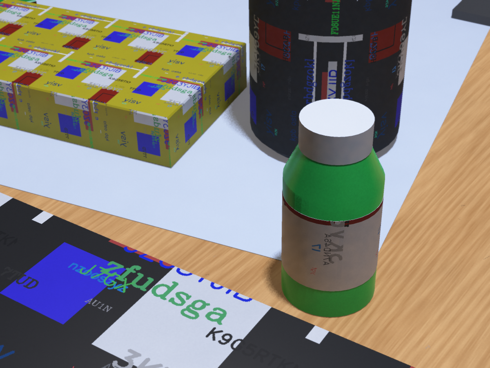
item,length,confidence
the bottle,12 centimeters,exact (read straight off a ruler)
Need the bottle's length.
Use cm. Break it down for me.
Real size = 12.0 cm (your figure)
So the length is 12.0 cm.
